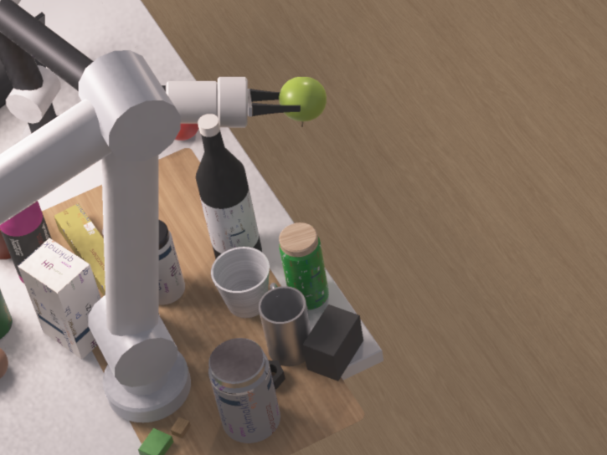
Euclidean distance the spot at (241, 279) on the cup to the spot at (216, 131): 0.28 meters.
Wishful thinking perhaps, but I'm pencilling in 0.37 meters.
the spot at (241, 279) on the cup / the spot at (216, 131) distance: 0.28 meters.
